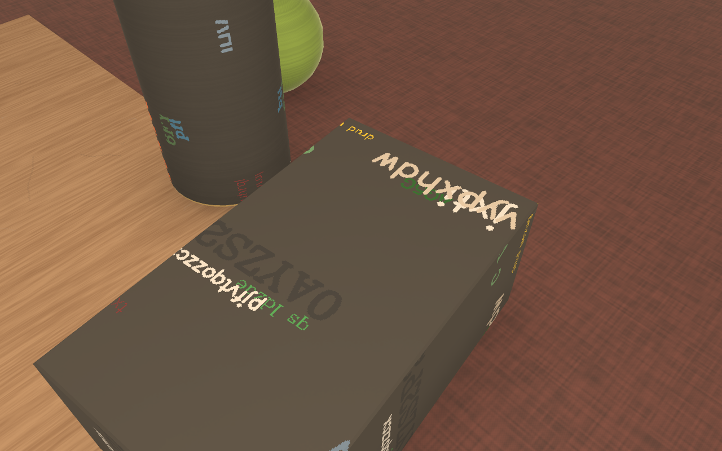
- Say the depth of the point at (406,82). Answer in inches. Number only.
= 15.2
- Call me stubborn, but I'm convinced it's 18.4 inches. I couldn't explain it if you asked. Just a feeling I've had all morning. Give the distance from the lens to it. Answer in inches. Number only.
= 15.2
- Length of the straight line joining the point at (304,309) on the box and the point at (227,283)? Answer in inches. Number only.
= 1.1
